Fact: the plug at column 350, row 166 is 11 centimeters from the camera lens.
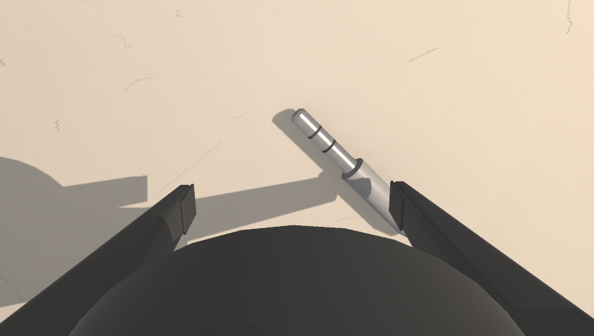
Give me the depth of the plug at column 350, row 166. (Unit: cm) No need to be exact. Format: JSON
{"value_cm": 11}
